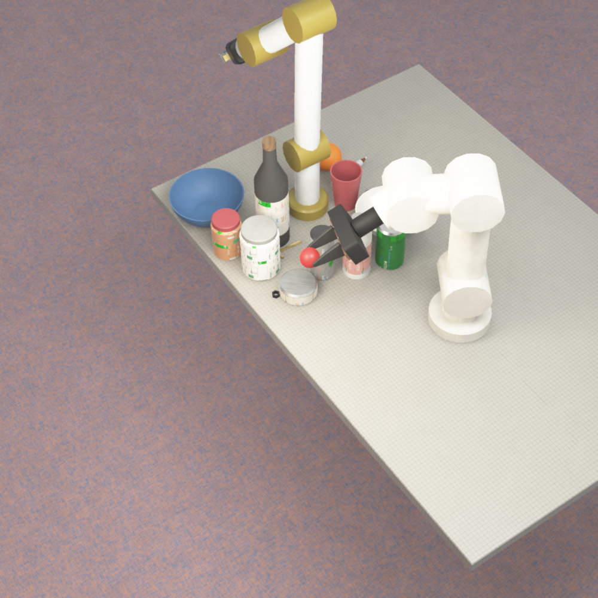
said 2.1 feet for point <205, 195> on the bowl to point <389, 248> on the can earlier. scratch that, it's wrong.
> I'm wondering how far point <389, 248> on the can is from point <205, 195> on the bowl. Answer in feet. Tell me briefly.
That's roughly 1.6 feet.
